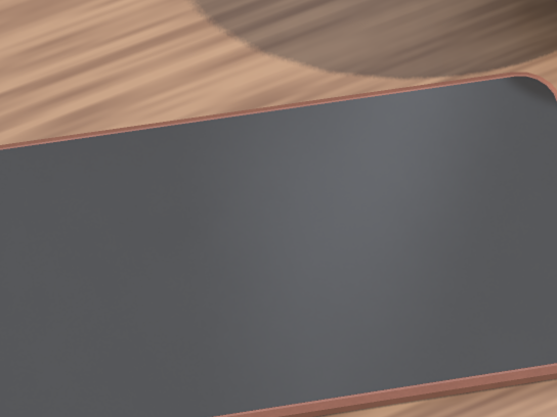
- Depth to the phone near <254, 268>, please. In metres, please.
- Around 0.425 meters
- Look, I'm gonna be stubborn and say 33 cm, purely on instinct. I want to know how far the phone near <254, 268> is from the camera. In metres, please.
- Around 0.425 meters
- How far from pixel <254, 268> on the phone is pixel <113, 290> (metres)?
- Around 0.033 meters
